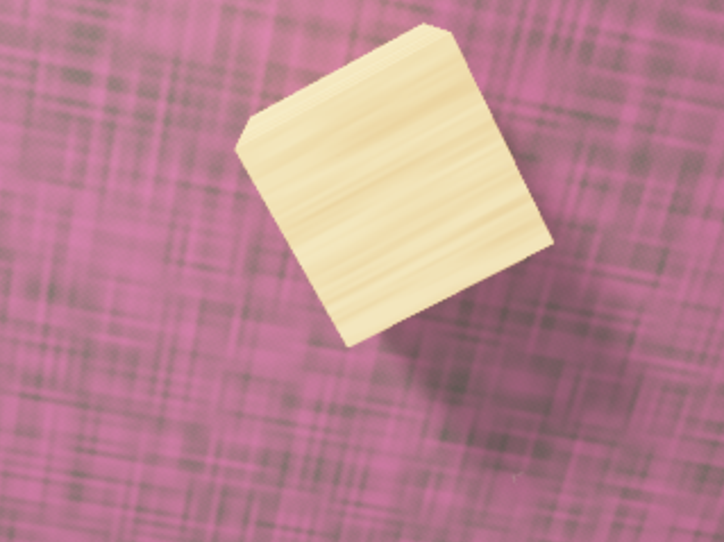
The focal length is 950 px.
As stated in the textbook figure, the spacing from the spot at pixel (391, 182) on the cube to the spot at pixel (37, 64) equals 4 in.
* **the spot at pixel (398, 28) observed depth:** 9 in
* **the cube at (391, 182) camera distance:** 8 in
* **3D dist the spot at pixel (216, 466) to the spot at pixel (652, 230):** 5 in
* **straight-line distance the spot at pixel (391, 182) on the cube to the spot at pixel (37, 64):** 4 in
